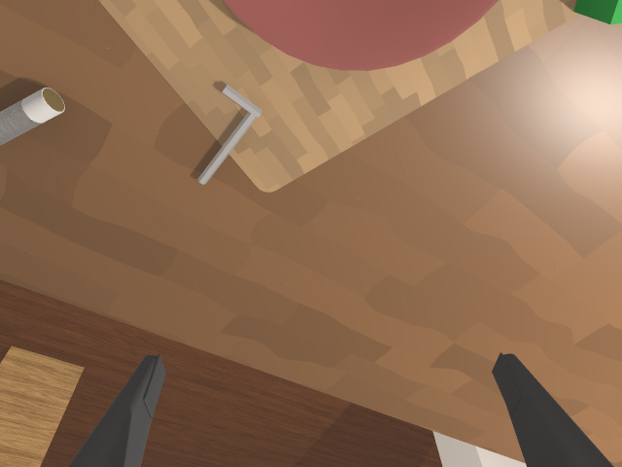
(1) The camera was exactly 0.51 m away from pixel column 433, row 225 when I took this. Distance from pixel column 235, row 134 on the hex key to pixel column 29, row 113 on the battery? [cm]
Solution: 18.7 centimeters
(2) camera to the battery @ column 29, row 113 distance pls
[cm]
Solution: 37.7 centimeters
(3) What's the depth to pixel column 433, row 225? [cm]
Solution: 51 centimeters
